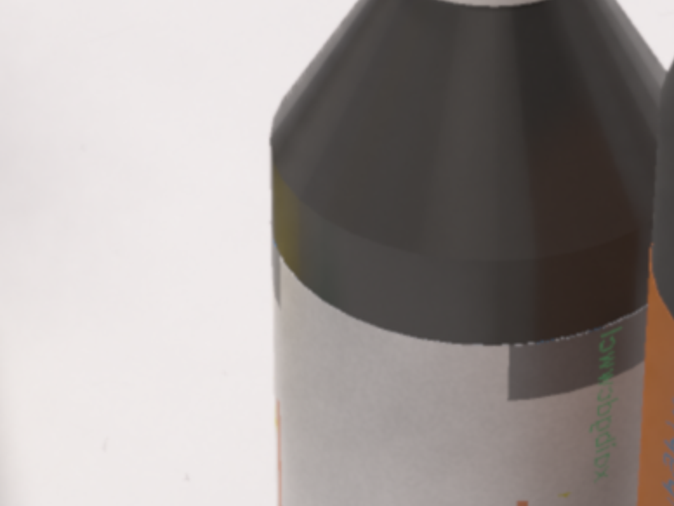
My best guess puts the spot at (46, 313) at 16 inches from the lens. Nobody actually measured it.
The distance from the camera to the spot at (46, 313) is 25 inches.
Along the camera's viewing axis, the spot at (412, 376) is 19 inches out.
